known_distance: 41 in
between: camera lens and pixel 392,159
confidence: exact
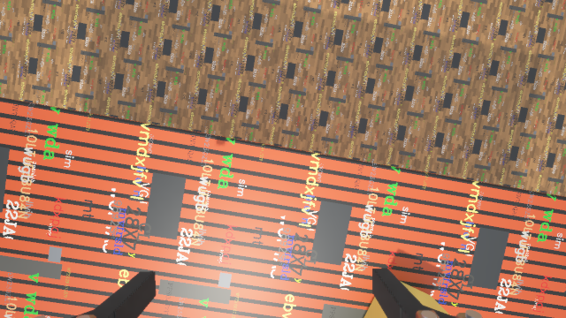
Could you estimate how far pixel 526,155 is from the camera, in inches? about 42 in
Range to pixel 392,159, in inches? 41 in
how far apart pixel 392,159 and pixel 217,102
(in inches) about 27 in
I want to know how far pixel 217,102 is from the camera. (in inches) about 40 in
